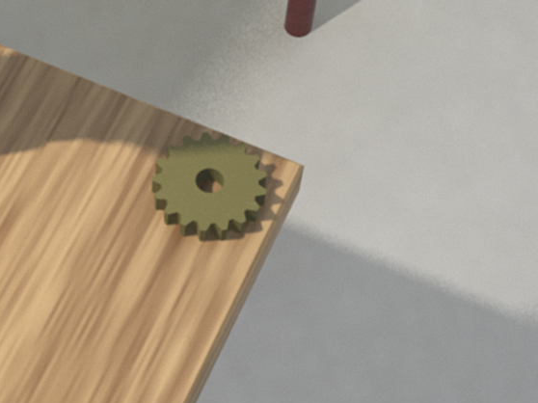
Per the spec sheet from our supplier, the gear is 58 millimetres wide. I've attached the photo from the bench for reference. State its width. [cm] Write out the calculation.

Actual size ≈ 5.8 cm (from the question)
So the width is 5.8 cm.
